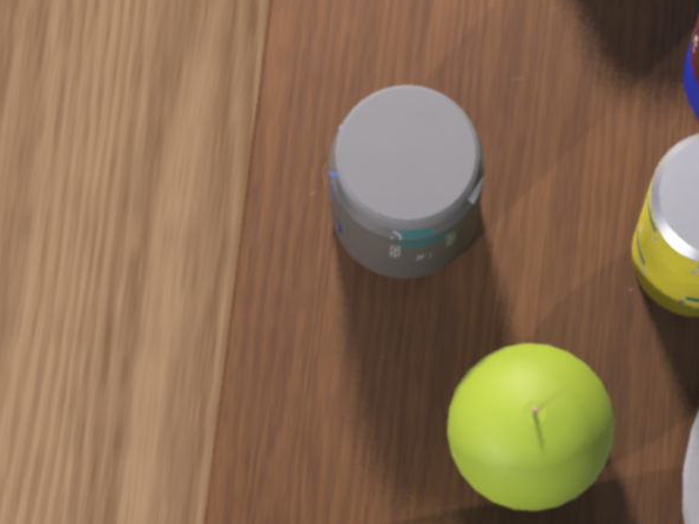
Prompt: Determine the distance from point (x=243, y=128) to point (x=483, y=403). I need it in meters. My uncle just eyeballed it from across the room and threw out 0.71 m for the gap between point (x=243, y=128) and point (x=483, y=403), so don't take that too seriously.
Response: 0.98

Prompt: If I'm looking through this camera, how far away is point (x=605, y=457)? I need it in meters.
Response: 1.64

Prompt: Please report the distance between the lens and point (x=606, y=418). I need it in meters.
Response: 1.64

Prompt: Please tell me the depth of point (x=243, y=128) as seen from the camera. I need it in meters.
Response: 2.58

